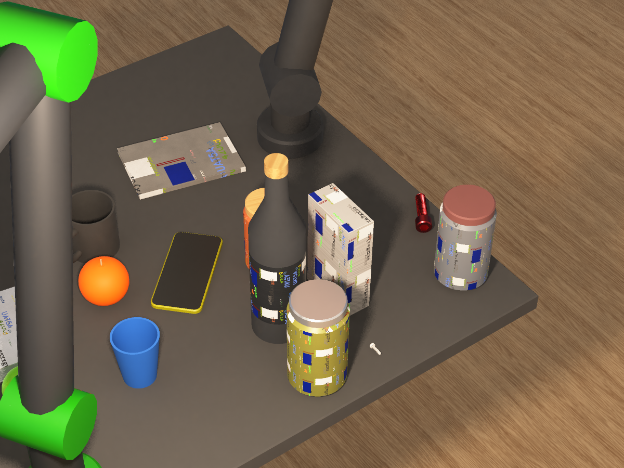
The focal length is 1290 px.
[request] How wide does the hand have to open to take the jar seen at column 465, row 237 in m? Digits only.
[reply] 0.08
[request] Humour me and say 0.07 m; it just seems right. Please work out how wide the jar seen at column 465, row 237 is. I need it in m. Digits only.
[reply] 0.08
